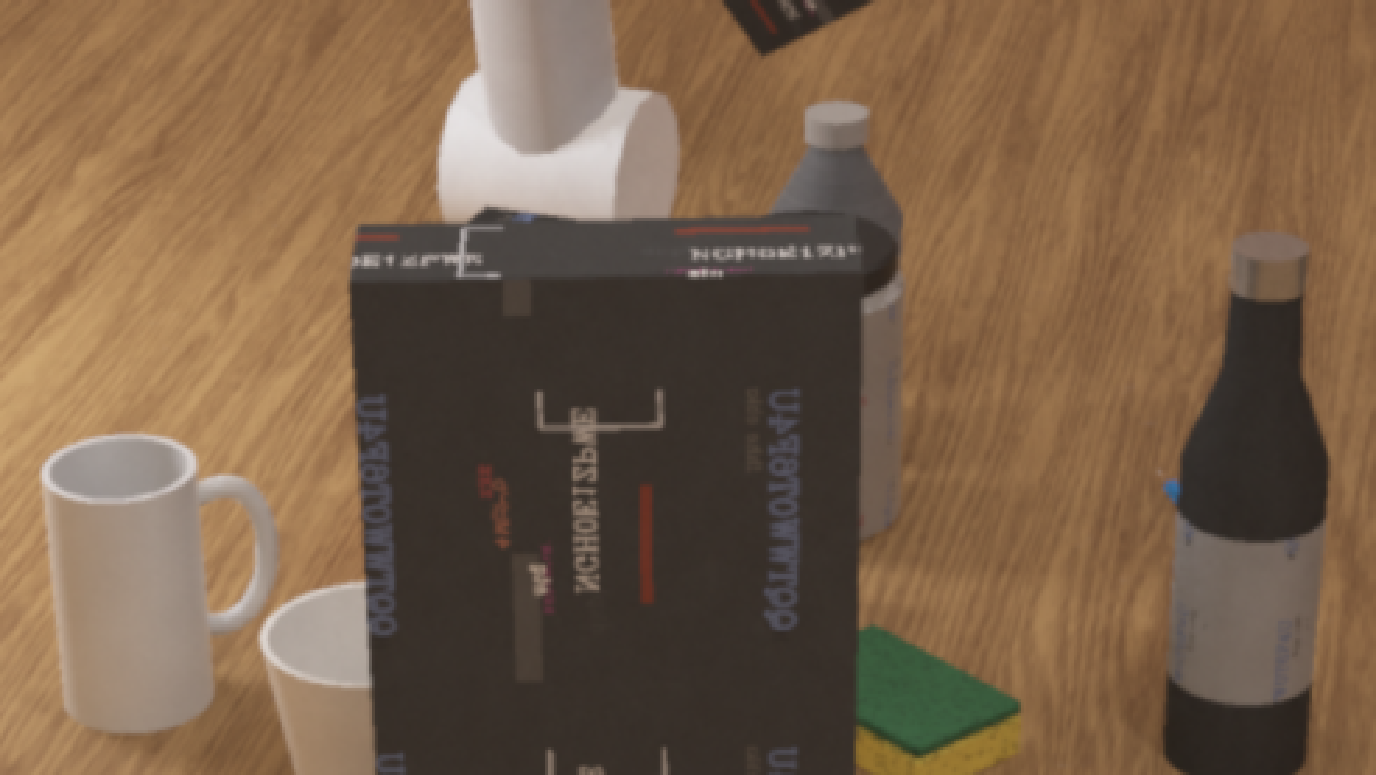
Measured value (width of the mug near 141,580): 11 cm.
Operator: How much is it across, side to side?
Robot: 11 cm.
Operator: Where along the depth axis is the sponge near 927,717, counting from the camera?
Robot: 170 cm.
